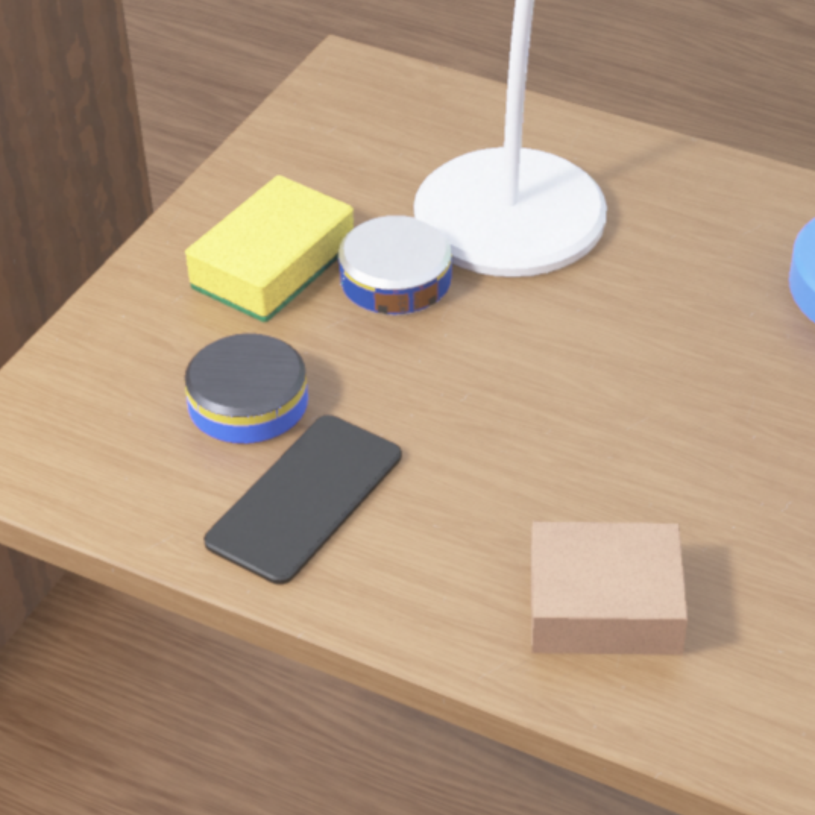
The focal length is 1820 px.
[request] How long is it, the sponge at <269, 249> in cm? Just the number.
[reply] 12.1
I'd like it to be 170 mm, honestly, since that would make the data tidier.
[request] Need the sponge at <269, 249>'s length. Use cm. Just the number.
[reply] 12.1
